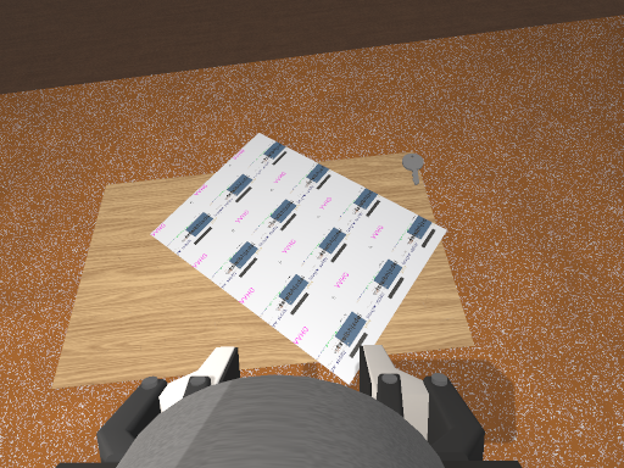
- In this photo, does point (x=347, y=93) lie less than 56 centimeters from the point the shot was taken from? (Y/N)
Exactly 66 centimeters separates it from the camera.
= N
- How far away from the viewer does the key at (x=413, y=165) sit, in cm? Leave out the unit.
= 55.7
